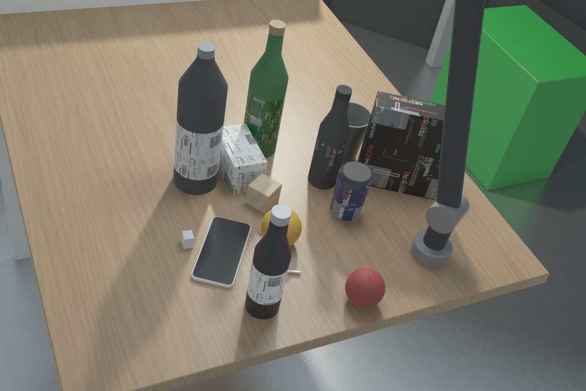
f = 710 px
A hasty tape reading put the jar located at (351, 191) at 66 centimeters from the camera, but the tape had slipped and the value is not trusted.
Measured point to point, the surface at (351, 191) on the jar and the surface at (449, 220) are 19 centimeters apart.
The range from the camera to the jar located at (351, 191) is 134 centimeters.
